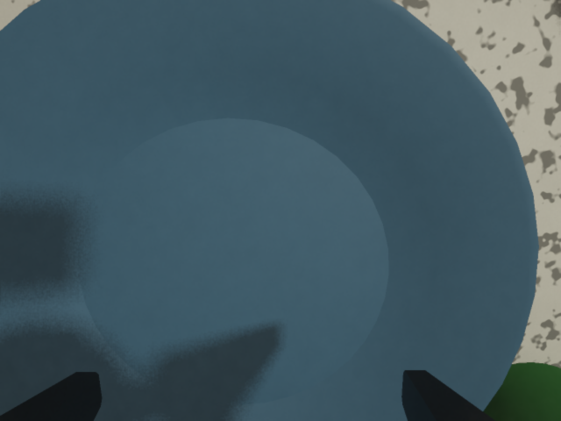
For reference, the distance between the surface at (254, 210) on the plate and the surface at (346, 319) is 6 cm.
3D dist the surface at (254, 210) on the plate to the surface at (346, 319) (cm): 6
